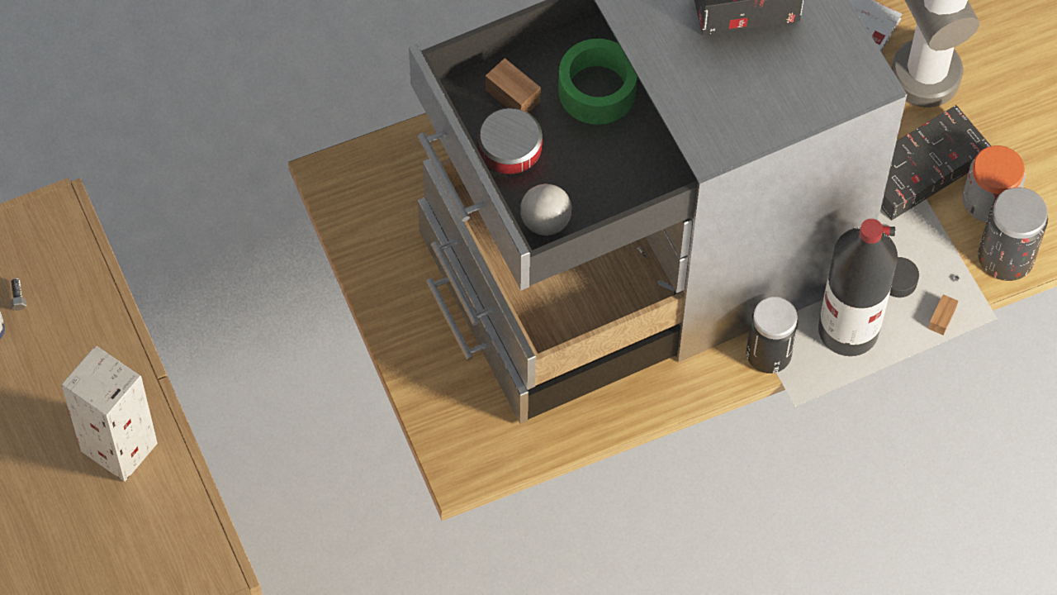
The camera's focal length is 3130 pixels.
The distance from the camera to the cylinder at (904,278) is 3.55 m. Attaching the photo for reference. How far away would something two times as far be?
7.1 m

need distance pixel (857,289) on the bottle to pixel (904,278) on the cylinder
0.19 m

